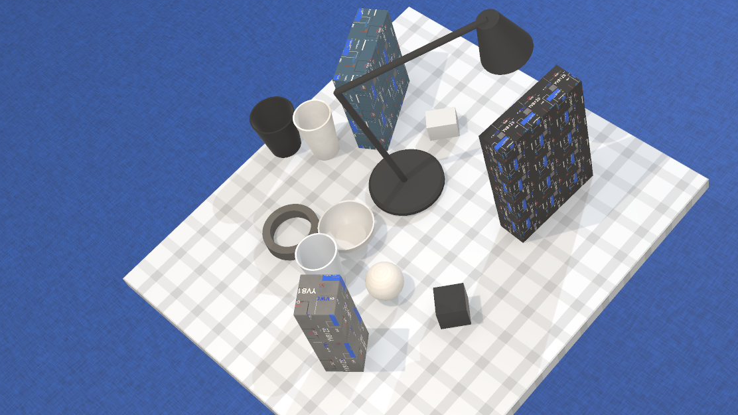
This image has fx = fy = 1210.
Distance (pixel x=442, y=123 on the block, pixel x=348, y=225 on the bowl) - 0.8 ft
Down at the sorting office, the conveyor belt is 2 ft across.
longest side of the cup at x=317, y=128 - 0.4 ft
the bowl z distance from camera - 7.2 ft
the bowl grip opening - 0.3 ft
